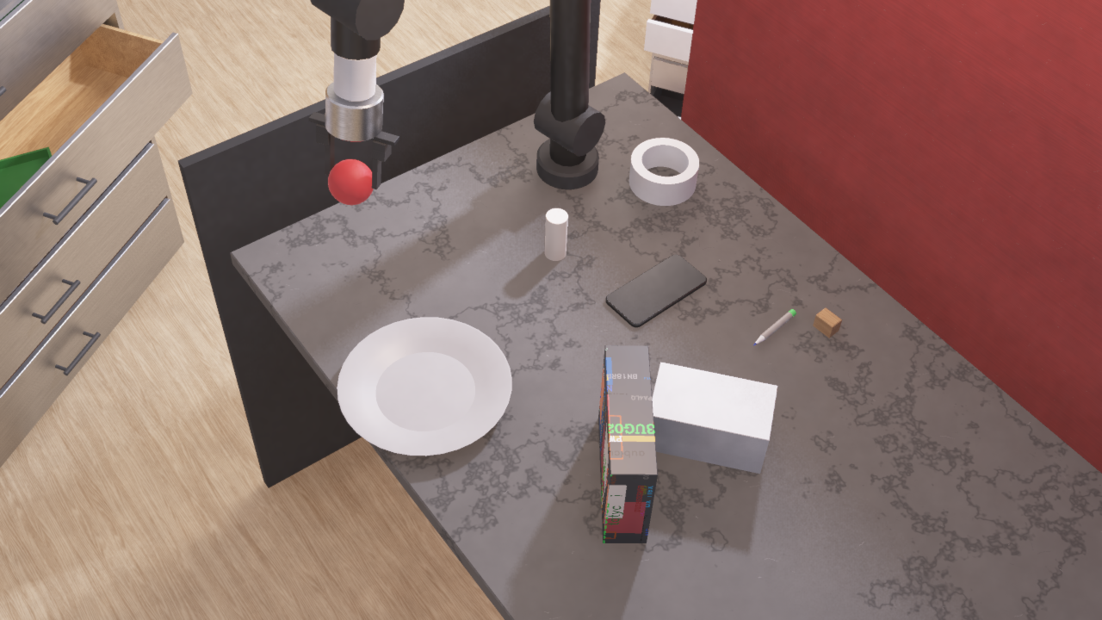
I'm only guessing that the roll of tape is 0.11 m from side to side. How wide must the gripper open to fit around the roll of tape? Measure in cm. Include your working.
Distance: about 199.3 cm
Opposite edges: (630, 168), (697, 175)
Apparent size = sqrt((697 - 630)^2 + (175 - 168)^2) = 67 px
Focal length: about 1250 px
True size = distance * apparent size / focal length = 199.3 * 67 / 1250 = 10.7 cm
